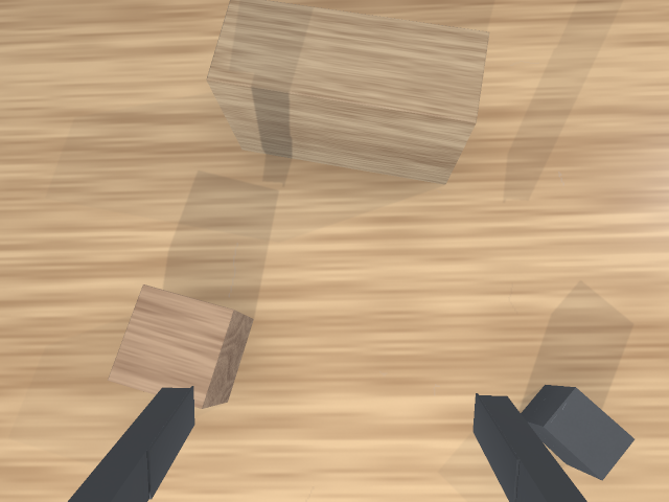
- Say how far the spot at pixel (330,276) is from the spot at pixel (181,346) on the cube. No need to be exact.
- Approx. 0.08 meters.
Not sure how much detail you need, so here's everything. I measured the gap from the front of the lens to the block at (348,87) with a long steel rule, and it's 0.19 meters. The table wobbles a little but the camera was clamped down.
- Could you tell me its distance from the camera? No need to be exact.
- 0.19 meters.
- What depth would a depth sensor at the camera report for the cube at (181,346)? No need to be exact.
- Approx. 0.19 meters.
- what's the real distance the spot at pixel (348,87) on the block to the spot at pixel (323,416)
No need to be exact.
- Approx. 0.15 meters.
